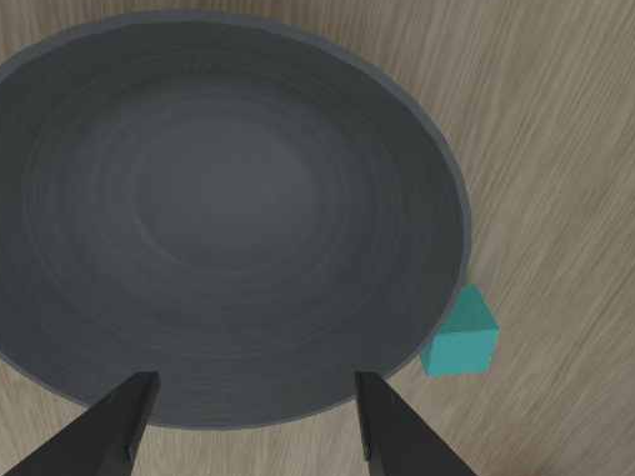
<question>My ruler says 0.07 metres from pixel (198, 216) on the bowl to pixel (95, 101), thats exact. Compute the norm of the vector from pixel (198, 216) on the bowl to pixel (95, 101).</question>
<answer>0.07 metres</answer>
